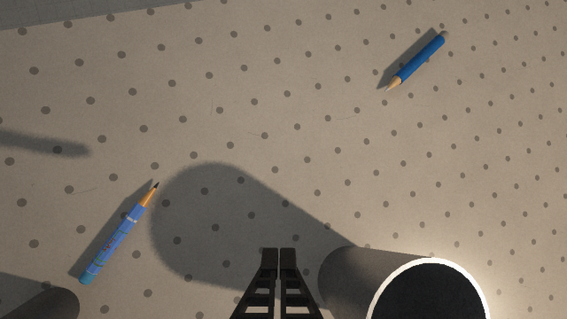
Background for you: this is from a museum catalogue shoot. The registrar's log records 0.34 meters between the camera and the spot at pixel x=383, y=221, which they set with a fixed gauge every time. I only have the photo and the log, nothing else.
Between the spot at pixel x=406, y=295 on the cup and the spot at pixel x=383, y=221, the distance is 0.078 meters.
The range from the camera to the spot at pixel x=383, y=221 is 0.34 meters.
